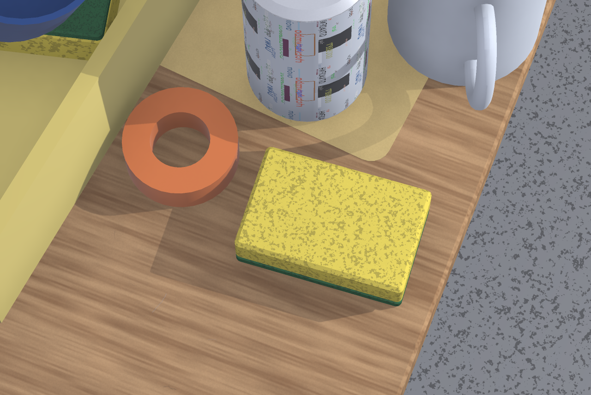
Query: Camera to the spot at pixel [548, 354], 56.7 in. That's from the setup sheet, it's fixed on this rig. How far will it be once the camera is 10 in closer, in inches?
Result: 46.7 in
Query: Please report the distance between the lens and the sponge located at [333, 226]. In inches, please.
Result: Approx. 28.9 in
